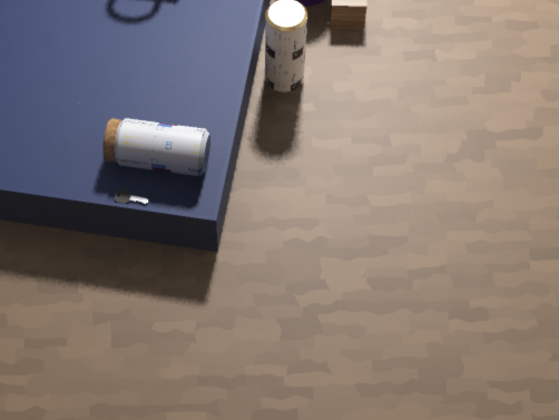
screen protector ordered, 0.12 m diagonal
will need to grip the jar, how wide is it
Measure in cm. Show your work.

Distance from the camera: about 153.9 cm
Opposite edges: (153, 168), (159, 122)
Span in the image = sqrt((159 - 153)^2 + (168 - 122)^2) = 46 px
Focal length: about 1220 px
Real span = distance from the camera * span in the image / focal length = 153.9 * 46 / 1220 = 5.8 cm
